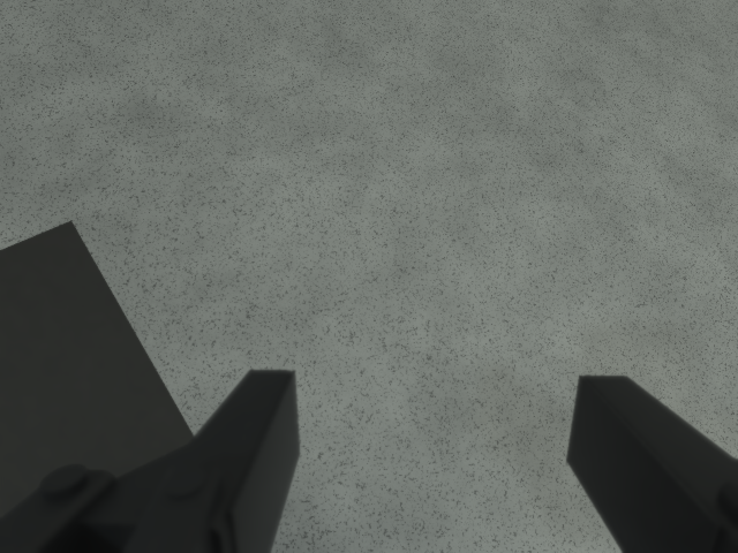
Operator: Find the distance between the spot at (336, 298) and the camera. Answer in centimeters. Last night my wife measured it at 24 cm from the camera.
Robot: 24
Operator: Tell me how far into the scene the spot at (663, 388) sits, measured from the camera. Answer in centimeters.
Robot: 25.8
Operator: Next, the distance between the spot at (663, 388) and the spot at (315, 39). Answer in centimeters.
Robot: 35.5
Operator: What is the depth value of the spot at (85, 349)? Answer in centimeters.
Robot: 20.5
